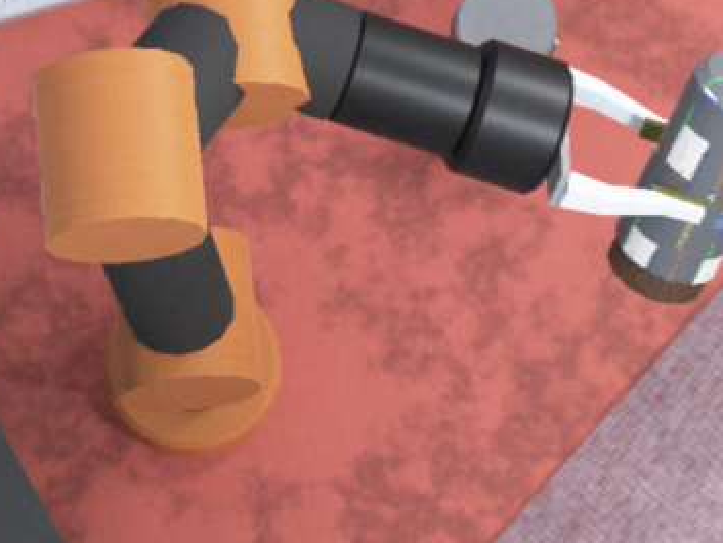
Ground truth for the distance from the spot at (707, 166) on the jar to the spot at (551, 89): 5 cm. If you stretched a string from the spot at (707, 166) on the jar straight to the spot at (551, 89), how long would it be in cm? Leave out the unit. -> 5
